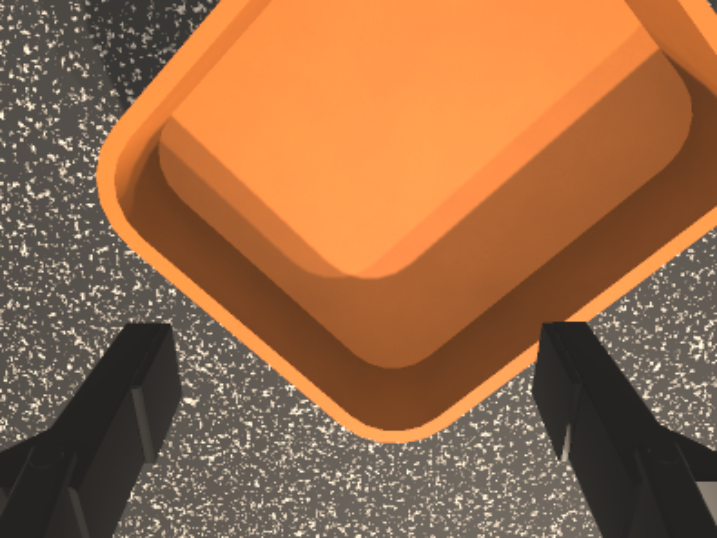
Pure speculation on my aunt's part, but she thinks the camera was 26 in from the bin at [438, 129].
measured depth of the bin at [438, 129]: 11 in
